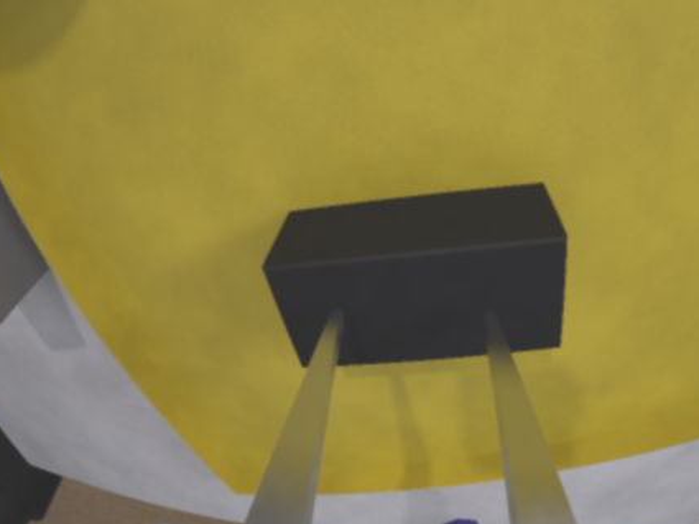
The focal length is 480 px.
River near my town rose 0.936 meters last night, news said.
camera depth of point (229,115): 0.12 meters
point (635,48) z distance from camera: 0.093 meters
